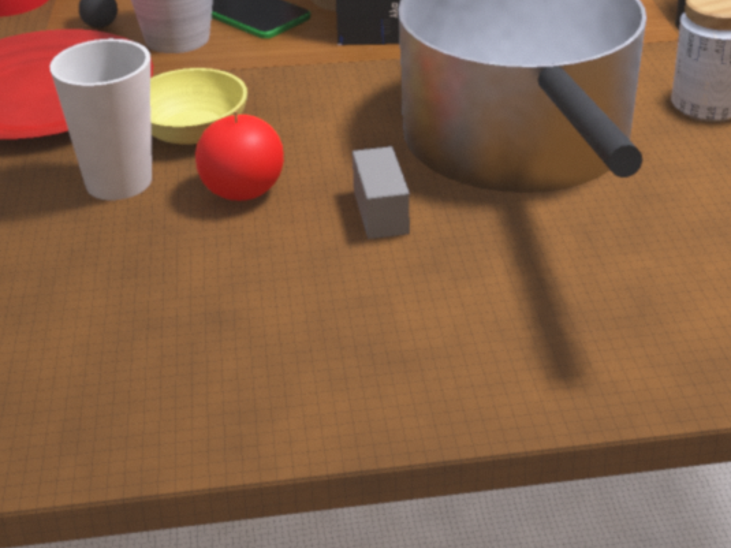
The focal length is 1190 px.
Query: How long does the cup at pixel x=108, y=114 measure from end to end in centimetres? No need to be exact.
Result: 13 centimetres
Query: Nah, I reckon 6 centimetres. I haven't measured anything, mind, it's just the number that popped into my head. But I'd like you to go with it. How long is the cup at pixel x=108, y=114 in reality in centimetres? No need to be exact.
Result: 13 centimetres
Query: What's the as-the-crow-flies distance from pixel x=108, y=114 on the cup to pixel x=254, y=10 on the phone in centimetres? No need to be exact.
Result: 36 centimetres
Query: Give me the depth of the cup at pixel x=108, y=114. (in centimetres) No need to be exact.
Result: 90 centimetres
